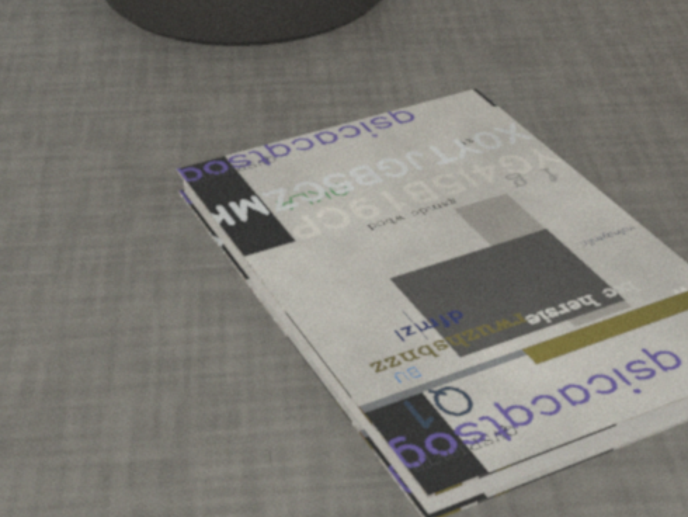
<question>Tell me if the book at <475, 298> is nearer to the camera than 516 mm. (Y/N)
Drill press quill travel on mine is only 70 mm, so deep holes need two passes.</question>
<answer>Y.</answer>
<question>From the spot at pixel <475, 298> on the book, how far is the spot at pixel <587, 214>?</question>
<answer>58 mm.</answer>
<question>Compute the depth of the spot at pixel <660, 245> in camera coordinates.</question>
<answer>431 mm.</answer>
